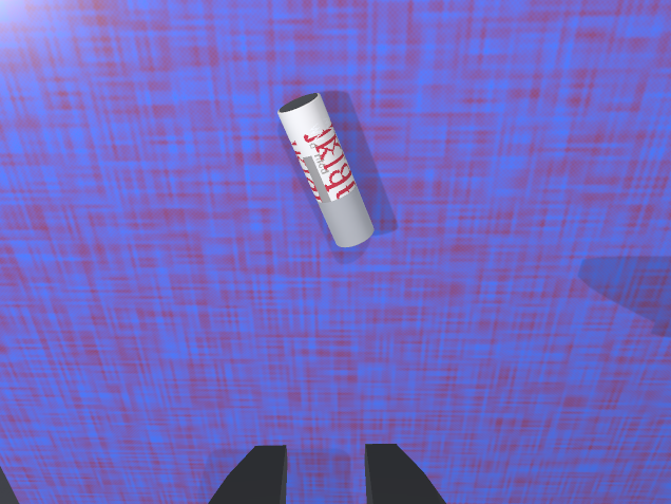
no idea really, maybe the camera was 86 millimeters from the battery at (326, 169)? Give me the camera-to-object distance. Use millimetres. 163
